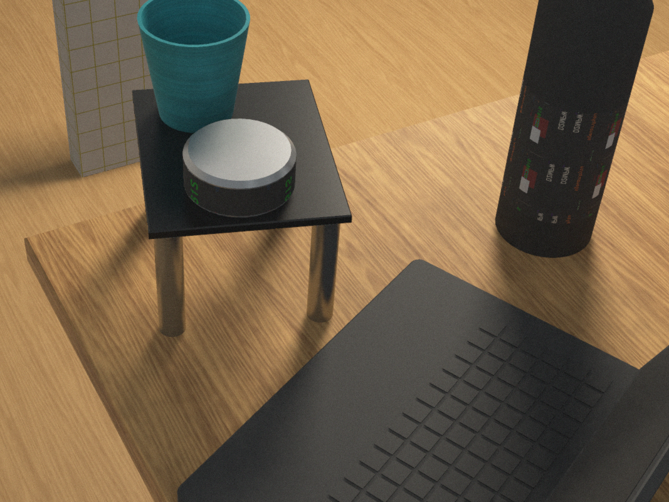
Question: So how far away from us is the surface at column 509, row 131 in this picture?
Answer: 116.5 centimetres

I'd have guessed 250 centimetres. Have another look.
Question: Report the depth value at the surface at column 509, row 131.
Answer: 116.5 centimetres

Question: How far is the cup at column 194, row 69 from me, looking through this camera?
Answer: 88.1 centimetres

